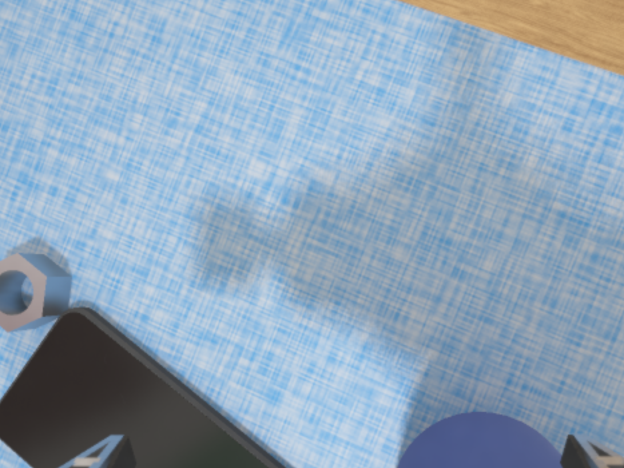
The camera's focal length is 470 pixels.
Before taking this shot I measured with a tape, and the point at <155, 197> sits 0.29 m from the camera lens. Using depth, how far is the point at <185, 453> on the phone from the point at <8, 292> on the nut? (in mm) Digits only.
142
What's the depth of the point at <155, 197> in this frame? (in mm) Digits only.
290
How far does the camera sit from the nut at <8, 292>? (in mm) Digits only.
292
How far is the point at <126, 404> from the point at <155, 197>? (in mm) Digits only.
121
